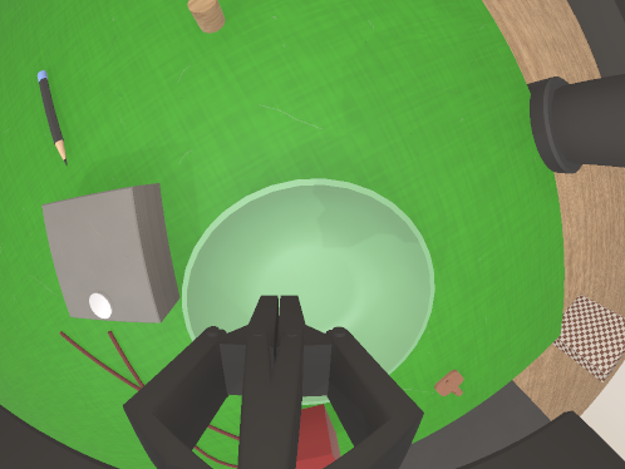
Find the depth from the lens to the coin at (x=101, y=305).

It's roughly 125 millimeters from the lens.

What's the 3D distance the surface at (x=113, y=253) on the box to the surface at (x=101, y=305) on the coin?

About 37 millimeters.

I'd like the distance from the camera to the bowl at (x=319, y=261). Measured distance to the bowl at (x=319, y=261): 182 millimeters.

Using the given value, 182 millimeters.

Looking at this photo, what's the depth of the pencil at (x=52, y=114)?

Depth: 128 millimeters.

